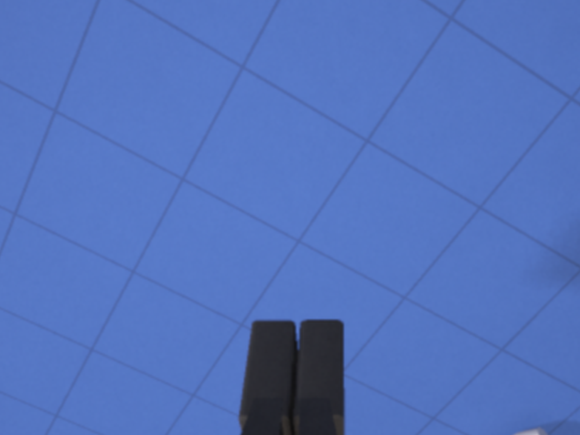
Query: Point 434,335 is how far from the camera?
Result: About 6.8 inches.
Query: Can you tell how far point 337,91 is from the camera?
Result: About 5.5 inches.
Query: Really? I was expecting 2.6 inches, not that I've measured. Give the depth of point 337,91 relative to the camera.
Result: About 5.5 inches.
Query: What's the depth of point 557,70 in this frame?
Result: About 5.1 inches.
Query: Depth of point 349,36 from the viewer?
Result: About 5.2 inches.
